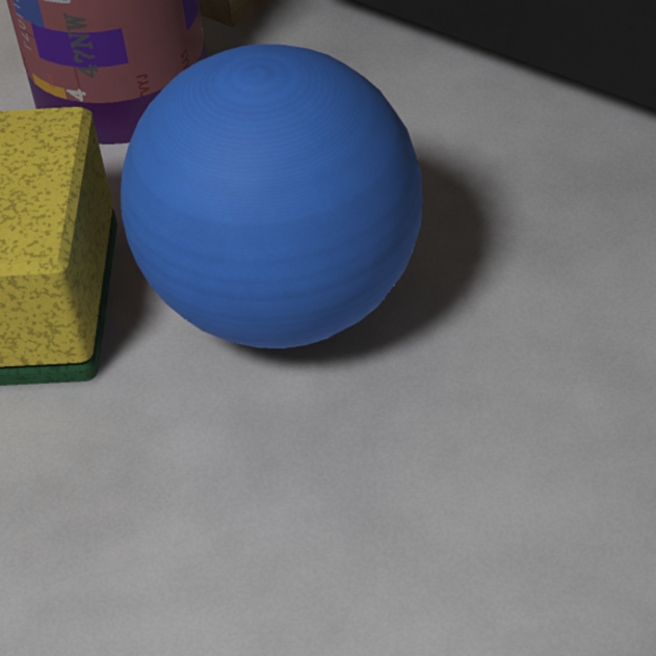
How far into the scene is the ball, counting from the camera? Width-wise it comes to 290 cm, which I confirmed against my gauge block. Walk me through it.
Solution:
290 cm can't be right, so I'll go by the picture.
Real size ≈ 6.9 cm
Endpoints: (121, 195), (421, 195)
Size in pixels = 421 − 121 = 300 px
Focal length ≈ 1480 px
Distance from the camera = focal length × real size ÷ size in pixels = 1480 × 6.9 ÷ 300 = 34.0 cm
